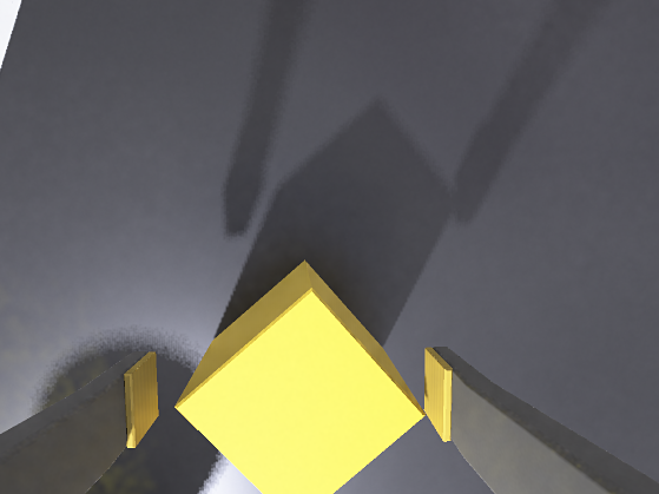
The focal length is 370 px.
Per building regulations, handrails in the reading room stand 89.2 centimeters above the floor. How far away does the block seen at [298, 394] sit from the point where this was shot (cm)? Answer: 11.1 centimetres, roughly.
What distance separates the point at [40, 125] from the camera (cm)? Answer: About 14.3 centimetres.
